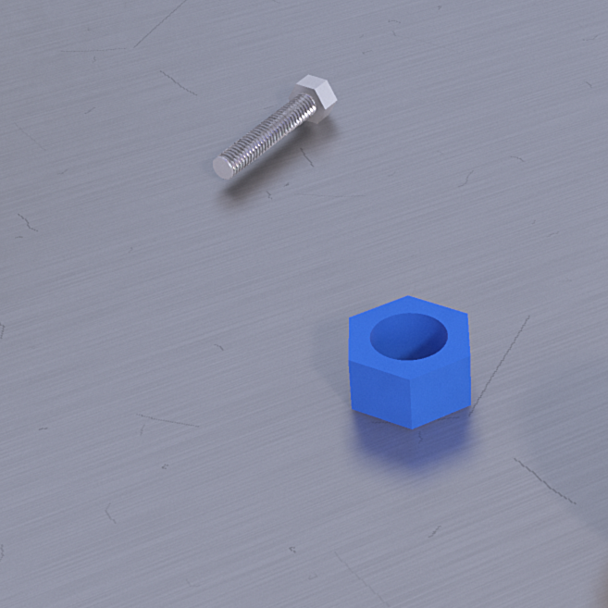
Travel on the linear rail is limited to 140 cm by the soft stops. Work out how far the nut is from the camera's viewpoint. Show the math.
Actual size ≈ 3.8 cm
Edge pixels: (349, 365), (469, 359)
Size in pixels = √((469 − 349)² + (365 − 359)²) = 120 px
Focal length ≈ 1760 px
Depth = focal length × actual size ÷ size in pixels = 1760 × 3.8 ÷ 120 = 55.7 cm
